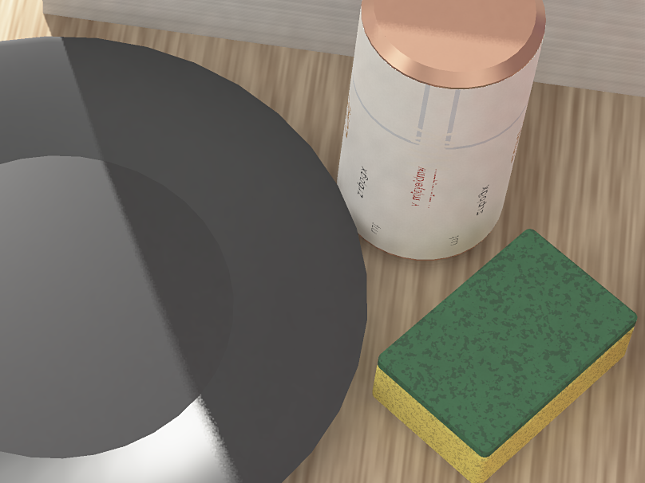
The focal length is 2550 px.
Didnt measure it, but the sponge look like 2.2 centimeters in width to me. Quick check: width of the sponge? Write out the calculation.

Depth ≈ 94.9 cm
Edges: (450, 295), (558, 414)
Span in pixels = √((558 - 450)² + (414 - 295)²) = 161 px
Physical span = depth · span in pixels / focal length = 94.9 · 161 / 2550 = 6.0 cm
